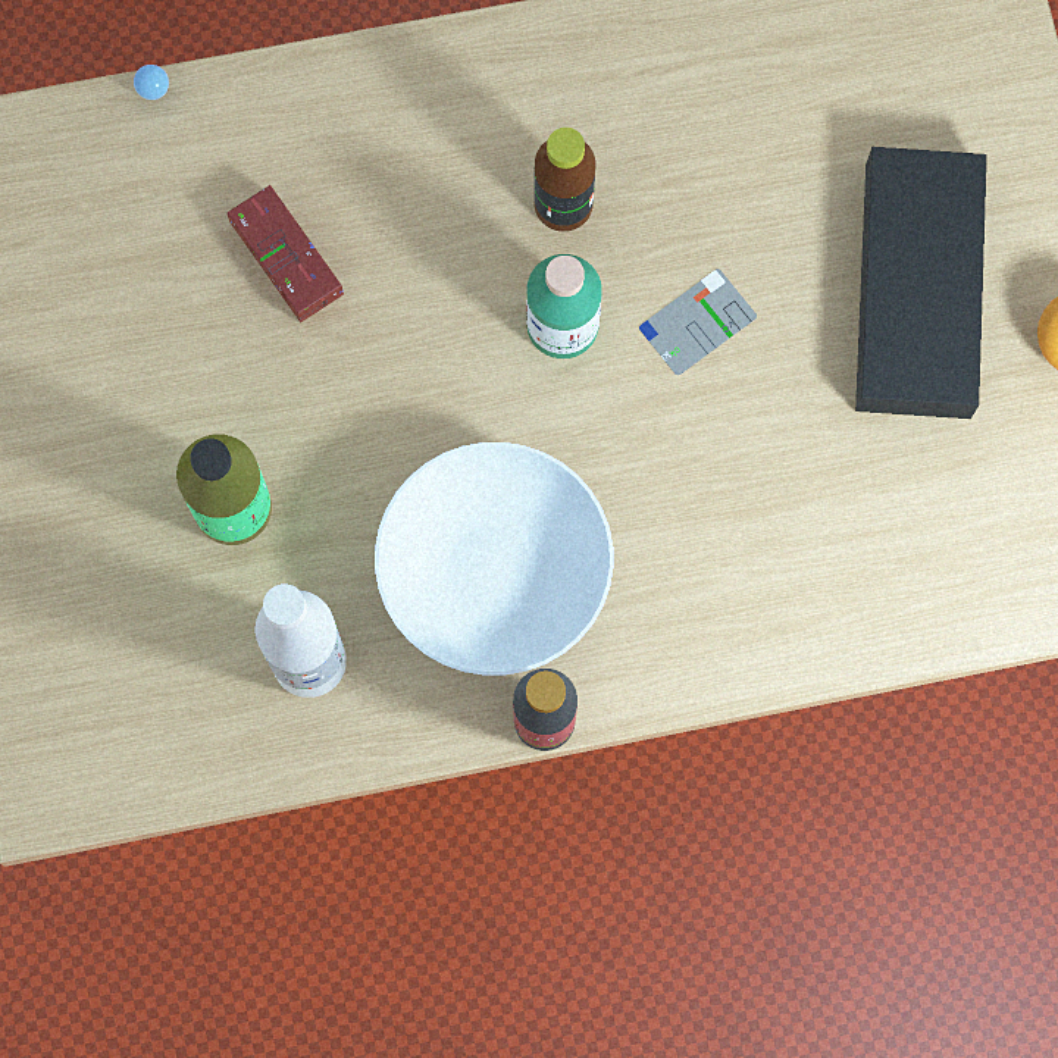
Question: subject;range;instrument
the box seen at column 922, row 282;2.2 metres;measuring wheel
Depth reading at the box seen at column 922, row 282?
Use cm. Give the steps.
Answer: Depth = 220.0 cm (your figure)
There's nothing to calculate: the depth is 220.0 cm.
